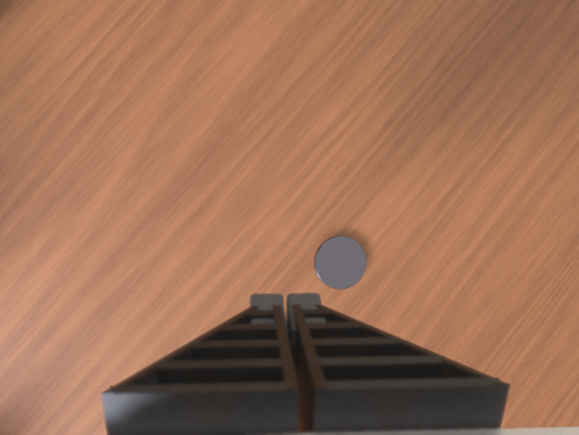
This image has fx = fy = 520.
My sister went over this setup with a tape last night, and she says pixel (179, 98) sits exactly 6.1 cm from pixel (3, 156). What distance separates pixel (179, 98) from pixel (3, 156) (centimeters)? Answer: 6.1 cm
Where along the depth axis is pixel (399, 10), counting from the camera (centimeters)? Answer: 19.6 cm
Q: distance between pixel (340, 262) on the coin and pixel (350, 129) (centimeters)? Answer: 4.9 cm
